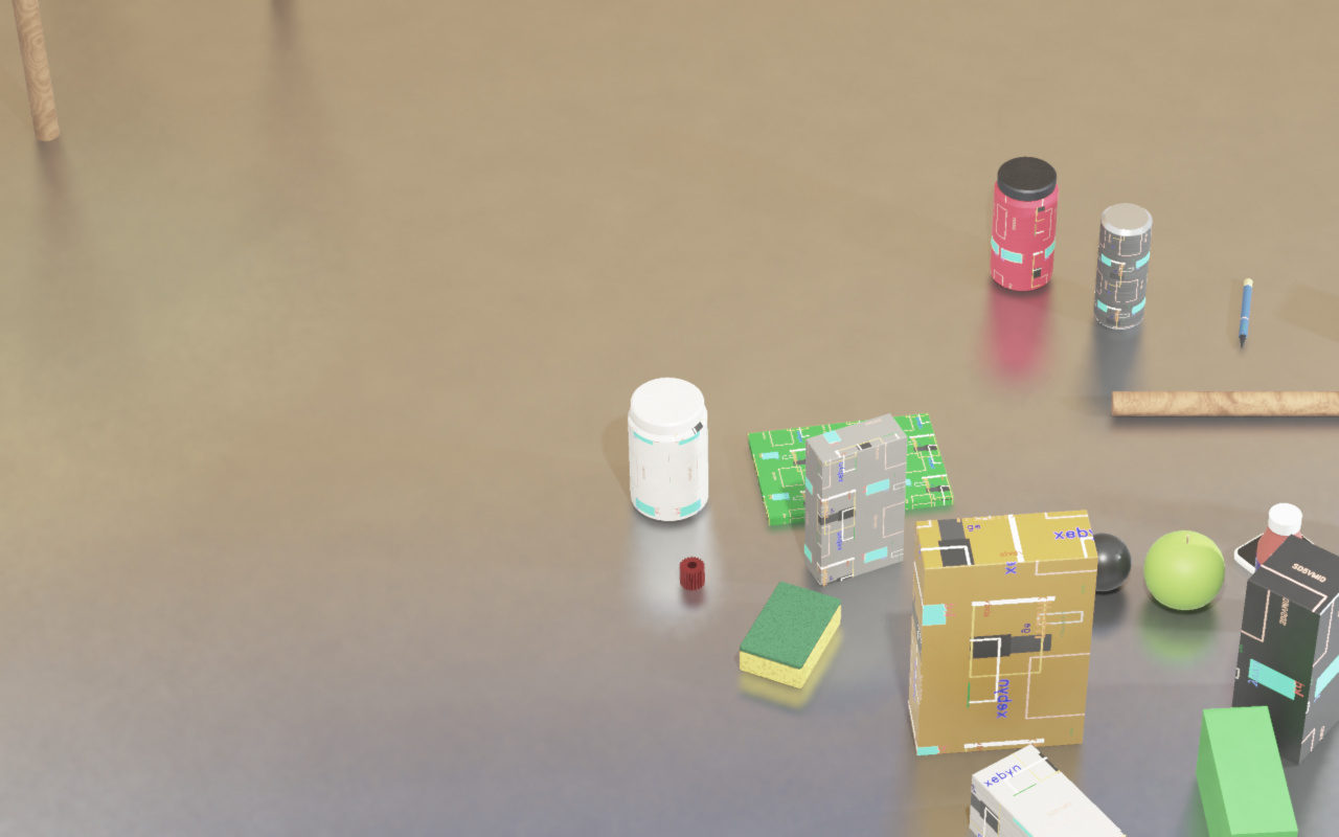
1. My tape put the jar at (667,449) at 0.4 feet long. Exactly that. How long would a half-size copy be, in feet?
0.2 feet
